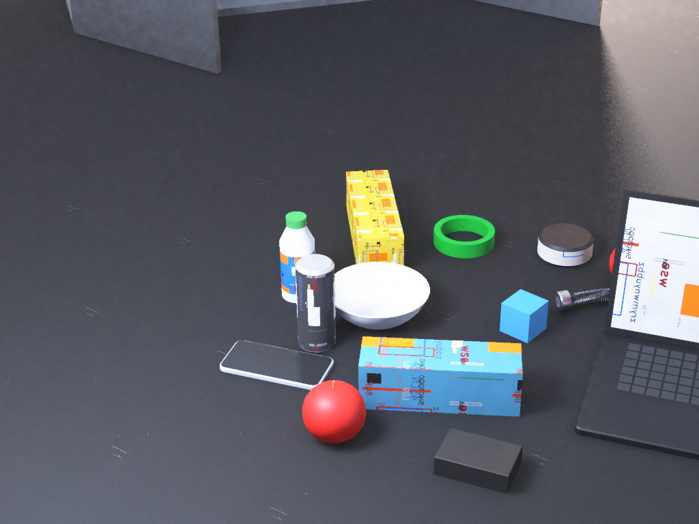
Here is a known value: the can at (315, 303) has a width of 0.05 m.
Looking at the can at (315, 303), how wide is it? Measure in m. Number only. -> 0.05
